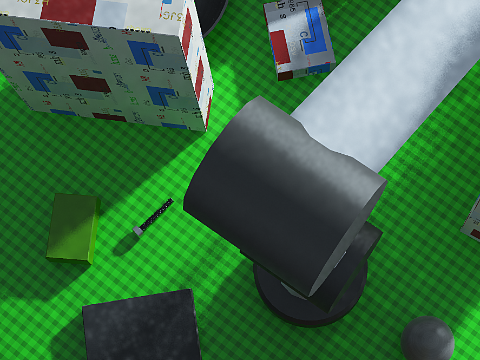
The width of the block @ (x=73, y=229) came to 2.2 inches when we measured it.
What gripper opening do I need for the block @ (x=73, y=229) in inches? 2.2
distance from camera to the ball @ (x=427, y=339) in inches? 49.3
